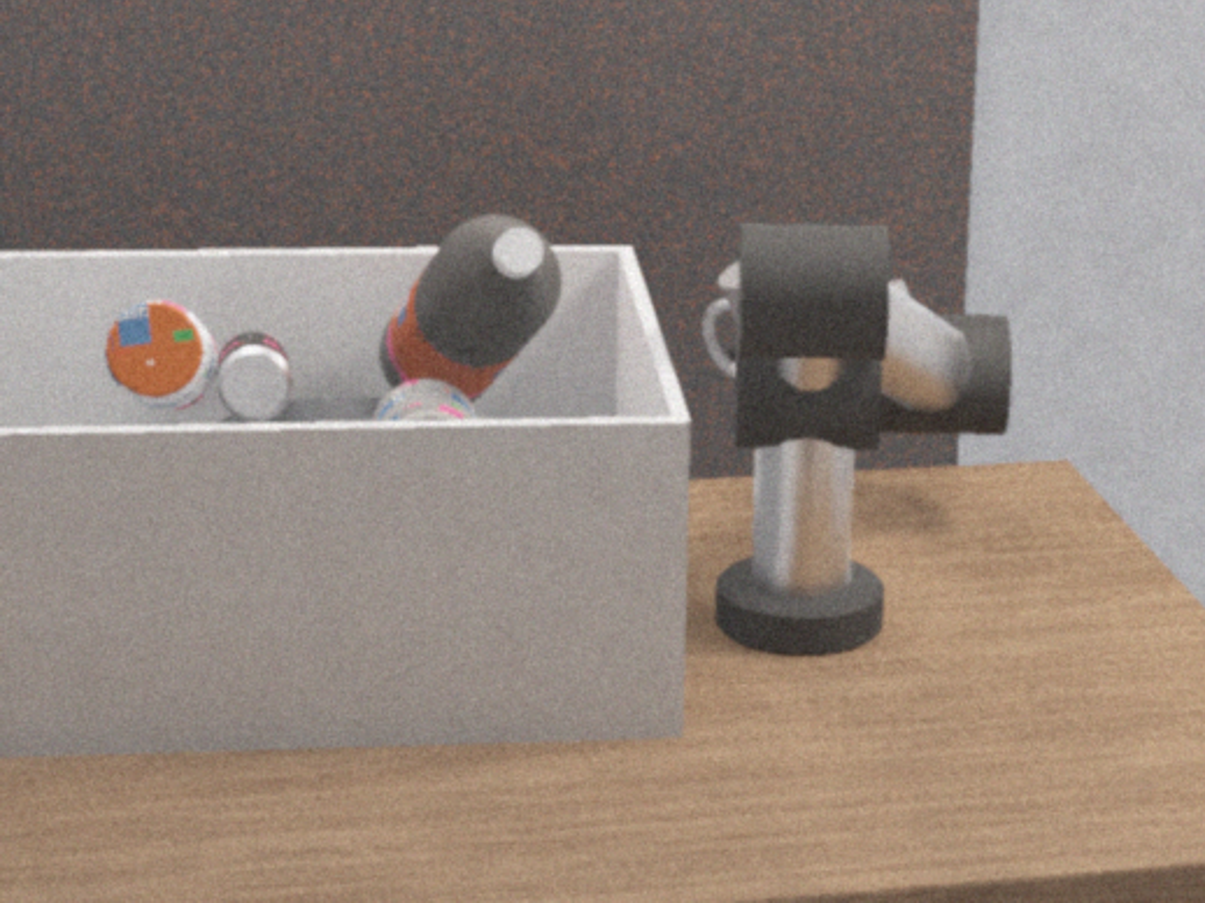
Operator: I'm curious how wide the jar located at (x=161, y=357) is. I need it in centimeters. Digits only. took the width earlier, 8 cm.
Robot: 8
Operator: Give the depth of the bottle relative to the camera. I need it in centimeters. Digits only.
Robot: 224
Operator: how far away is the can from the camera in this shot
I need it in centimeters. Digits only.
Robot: 237
